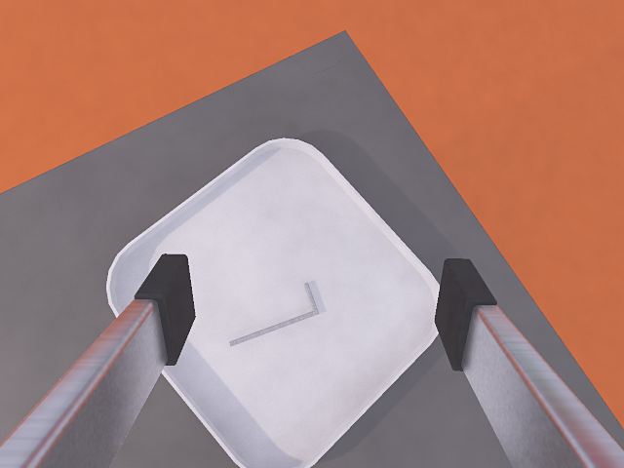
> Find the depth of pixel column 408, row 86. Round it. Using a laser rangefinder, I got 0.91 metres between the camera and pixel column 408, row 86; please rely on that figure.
0.91 metres
